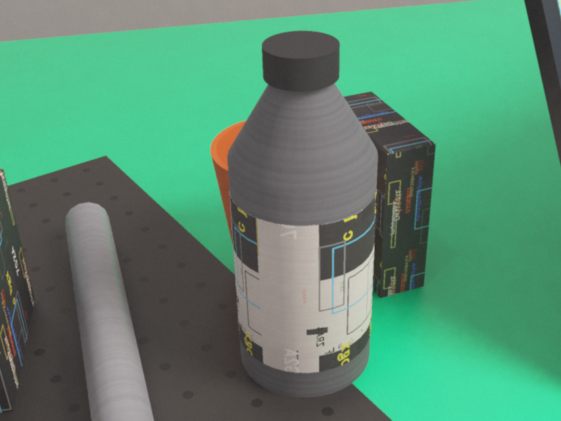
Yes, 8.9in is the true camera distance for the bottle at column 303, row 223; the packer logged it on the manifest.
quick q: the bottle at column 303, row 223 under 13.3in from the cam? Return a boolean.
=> True
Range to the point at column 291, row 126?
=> 8.7in.
